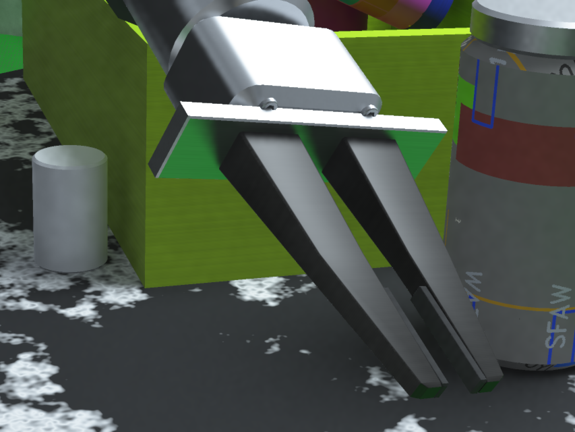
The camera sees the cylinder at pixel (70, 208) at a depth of 65.7 cm.
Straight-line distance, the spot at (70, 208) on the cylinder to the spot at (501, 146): 21.7 cm.
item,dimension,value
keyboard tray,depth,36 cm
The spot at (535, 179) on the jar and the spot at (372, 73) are 12.9 cm apart.
